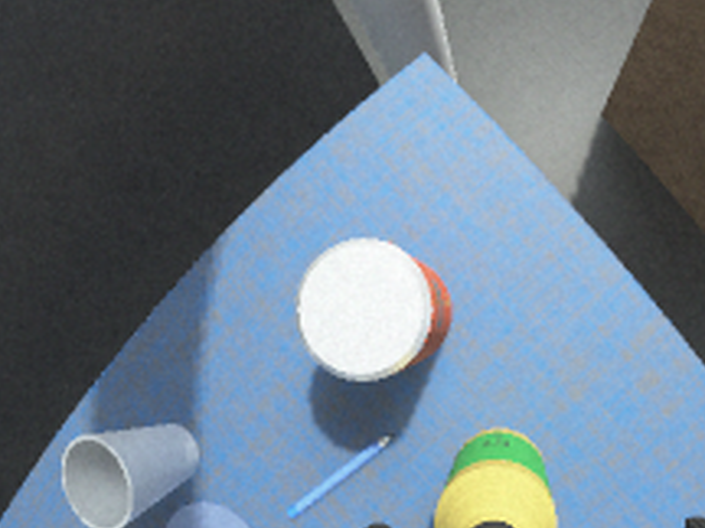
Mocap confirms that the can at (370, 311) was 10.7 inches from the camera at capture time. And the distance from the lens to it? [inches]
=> 10.7 inches
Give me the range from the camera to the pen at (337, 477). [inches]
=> 14.4 inches
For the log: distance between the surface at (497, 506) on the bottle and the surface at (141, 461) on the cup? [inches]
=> 8.9 inches
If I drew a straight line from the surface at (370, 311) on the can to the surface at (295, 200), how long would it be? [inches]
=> 6.1 inches
